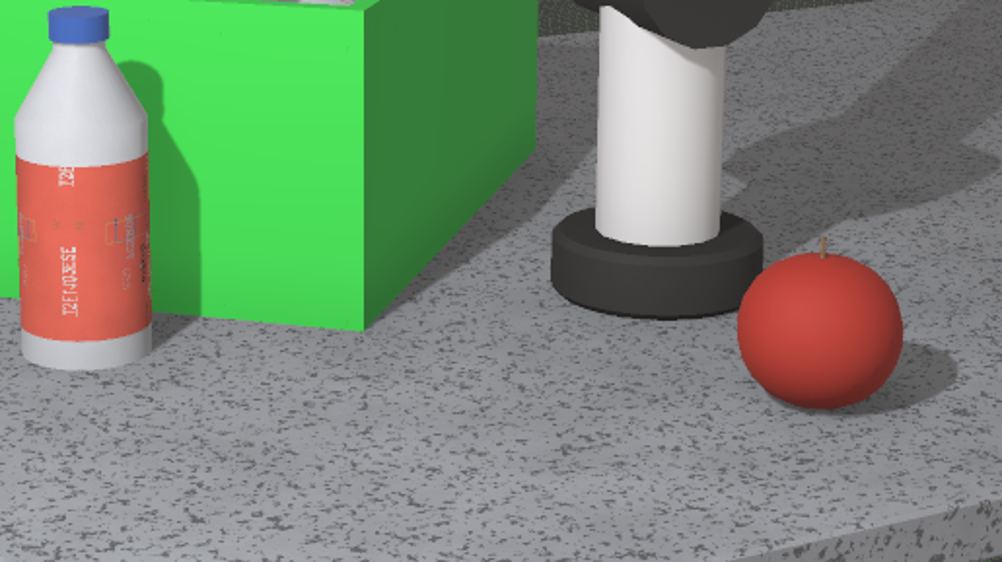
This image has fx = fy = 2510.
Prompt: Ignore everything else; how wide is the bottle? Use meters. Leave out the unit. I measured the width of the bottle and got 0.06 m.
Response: 0.06

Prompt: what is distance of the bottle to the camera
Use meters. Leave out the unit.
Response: 1.13

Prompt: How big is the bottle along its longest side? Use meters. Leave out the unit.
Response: 0.17

